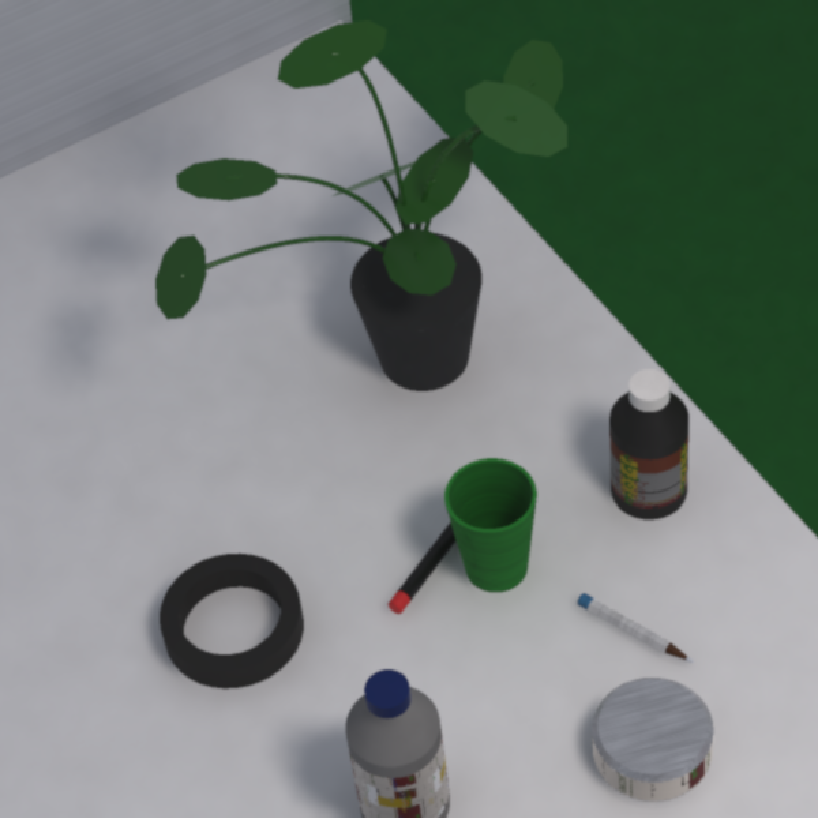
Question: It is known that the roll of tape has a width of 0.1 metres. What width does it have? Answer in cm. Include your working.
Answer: Real size = 10.0 cm (as stated)
So the width is 10.0 cm.
